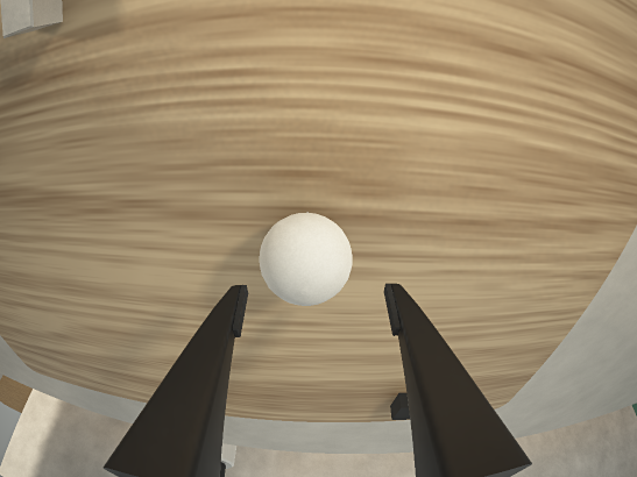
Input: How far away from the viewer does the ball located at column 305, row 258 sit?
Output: about 132 millimeters
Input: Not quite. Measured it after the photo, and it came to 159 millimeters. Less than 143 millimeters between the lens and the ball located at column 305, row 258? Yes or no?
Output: no
